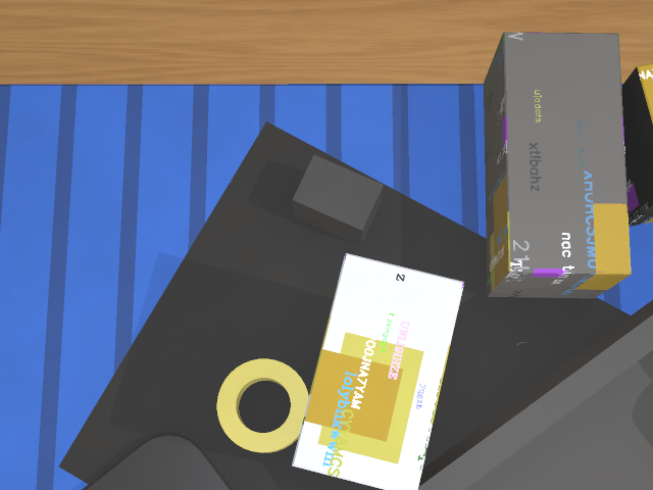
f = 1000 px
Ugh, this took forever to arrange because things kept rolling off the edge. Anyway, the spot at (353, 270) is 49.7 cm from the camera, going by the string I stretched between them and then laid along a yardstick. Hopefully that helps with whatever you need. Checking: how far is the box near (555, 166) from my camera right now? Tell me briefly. Measured from the camera, the box near (555, 166) is 58.9 cm away.
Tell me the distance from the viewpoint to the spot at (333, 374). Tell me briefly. In camera coordinates, the spot at (333, 374) has a depth of 48.6 cm.
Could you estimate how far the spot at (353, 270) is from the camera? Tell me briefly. The depth of the spot at (353, 270) is 49.7 cm.
